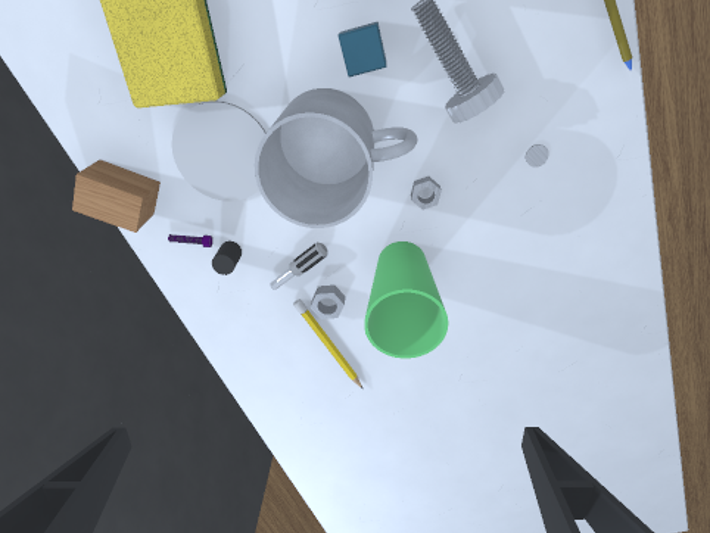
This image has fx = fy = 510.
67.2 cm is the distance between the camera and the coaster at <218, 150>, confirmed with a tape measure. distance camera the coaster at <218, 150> 67.2 cm
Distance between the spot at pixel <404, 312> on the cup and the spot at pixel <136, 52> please 44.6 cm
